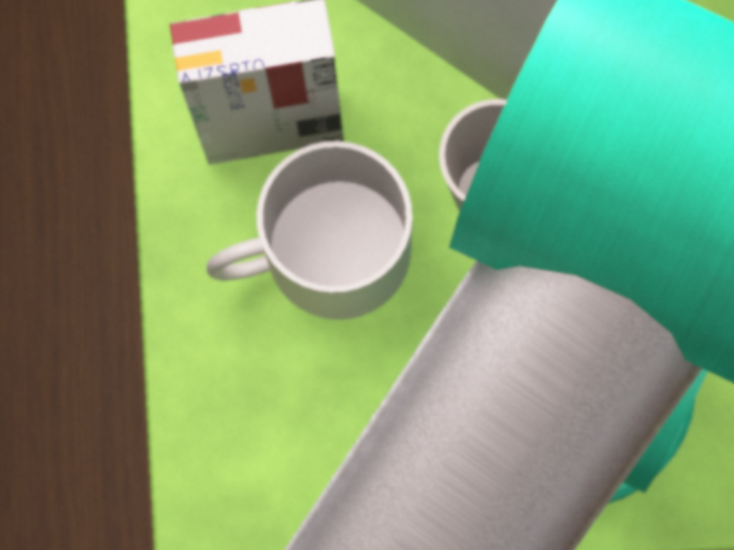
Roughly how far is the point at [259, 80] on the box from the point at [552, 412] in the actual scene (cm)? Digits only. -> 53.9
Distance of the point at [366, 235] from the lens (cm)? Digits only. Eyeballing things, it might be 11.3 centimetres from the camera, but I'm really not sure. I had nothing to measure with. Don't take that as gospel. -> 131.8
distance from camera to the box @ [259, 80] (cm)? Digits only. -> 118.3
